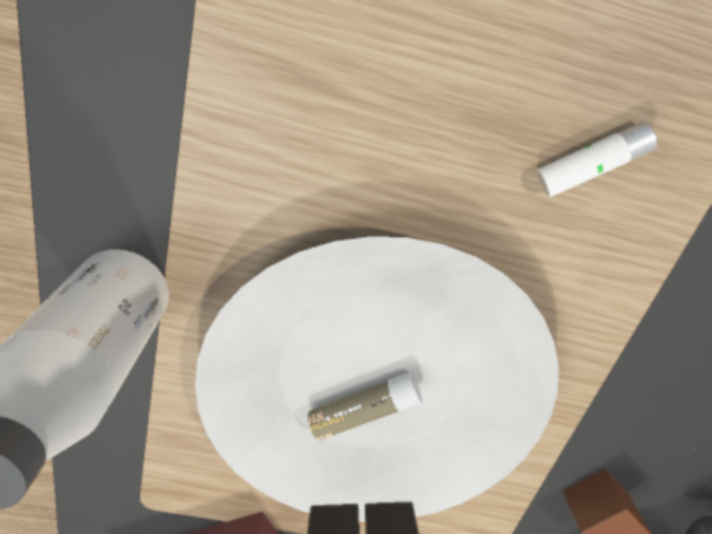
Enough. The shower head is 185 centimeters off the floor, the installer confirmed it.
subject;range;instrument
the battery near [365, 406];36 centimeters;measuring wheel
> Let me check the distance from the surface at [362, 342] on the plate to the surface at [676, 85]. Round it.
24 centimeters.
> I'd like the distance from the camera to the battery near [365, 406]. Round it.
36 centimeters.
